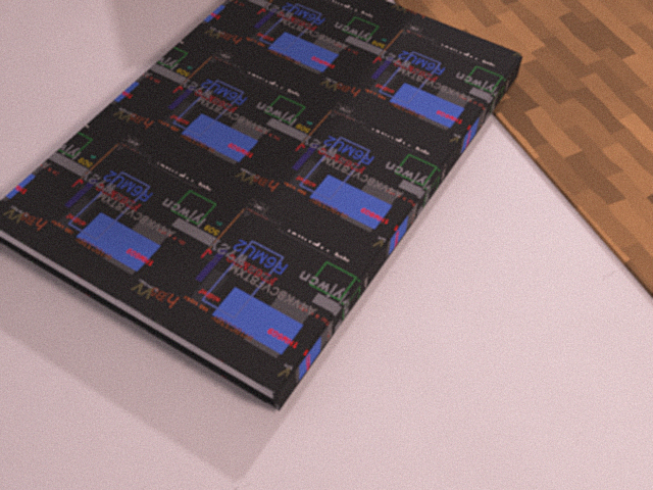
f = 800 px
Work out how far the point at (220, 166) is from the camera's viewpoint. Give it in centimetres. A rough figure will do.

I'd say 29 centimeters.

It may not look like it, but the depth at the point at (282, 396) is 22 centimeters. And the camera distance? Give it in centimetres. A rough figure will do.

You said it's 22 centimeters.

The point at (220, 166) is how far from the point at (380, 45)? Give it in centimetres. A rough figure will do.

It comes to 8 centimeters.

